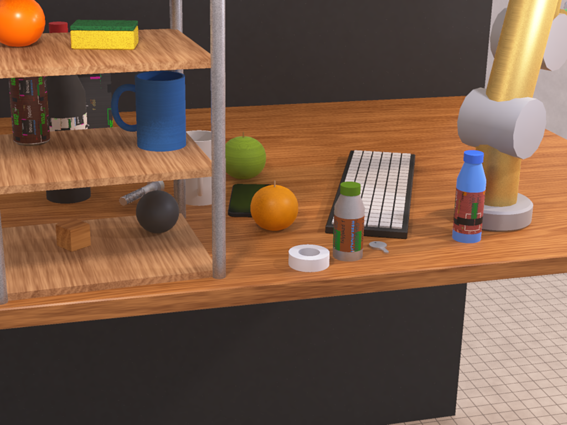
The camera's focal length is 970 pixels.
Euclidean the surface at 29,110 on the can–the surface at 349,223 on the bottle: 0.5 m.
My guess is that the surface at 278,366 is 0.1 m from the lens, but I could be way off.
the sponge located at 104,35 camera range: 1.3 m.
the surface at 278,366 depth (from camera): 2.6 m.
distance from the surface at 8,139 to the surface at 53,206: 0.2 m.
